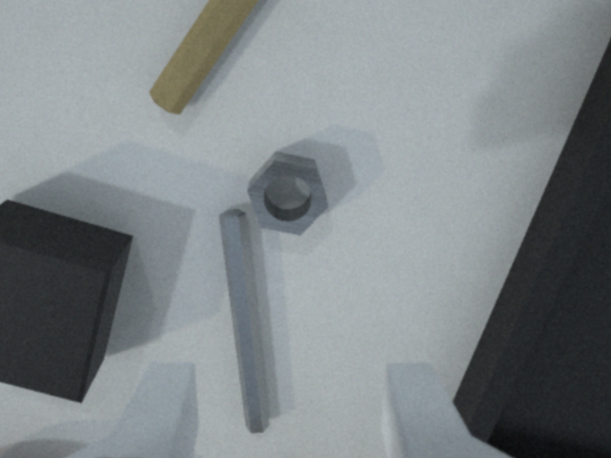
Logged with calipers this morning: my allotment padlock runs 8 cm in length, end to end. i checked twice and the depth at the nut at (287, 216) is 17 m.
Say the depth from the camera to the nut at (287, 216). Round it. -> Roughly 17 cm. The 17 m figure must have the wrong number or unit.
